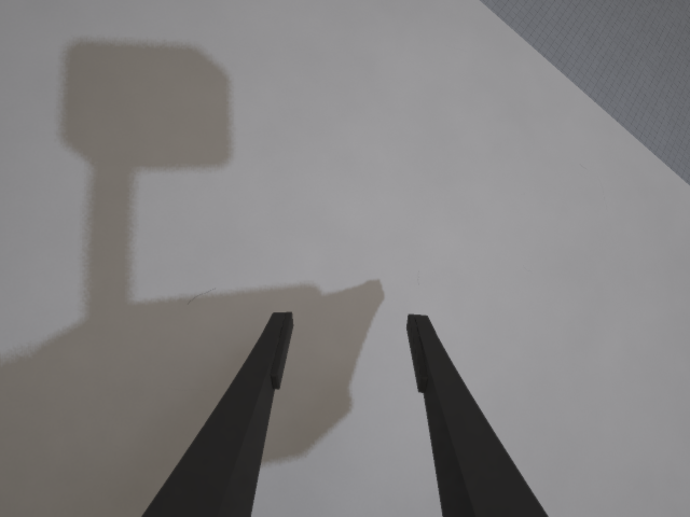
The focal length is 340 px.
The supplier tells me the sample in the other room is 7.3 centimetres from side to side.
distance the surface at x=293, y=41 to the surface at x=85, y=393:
16.9 centimetres.
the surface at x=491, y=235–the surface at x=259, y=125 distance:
12.1 centimetres.
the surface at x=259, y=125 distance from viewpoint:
14.9 centimetres.
